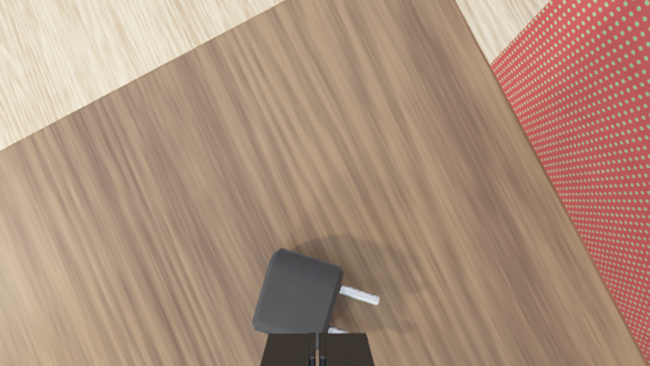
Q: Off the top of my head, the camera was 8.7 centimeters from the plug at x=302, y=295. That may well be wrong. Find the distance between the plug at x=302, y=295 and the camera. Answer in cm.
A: 17.6 centimeters
